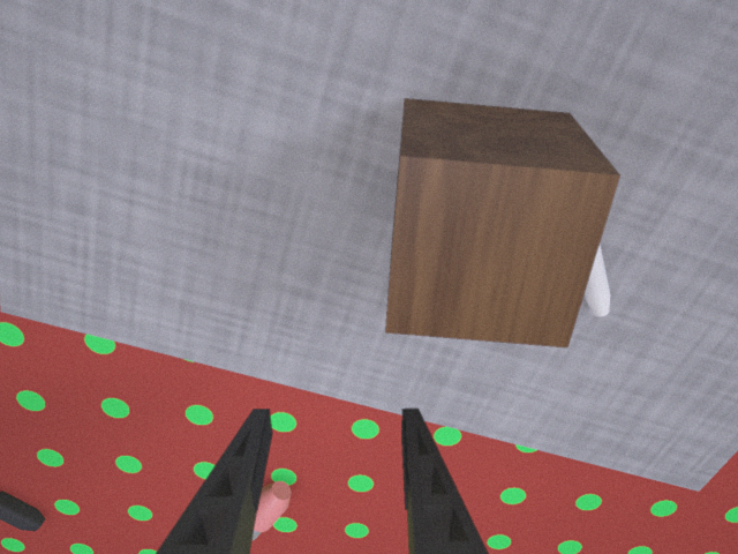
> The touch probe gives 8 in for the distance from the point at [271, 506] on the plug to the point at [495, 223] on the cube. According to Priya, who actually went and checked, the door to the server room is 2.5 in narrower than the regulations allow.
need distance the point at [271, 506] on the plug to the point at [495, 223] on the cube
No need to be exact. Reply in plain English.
It comes to 8 in.
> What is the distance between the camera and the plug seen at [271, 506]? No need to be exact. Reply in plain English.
It's 11 in away.
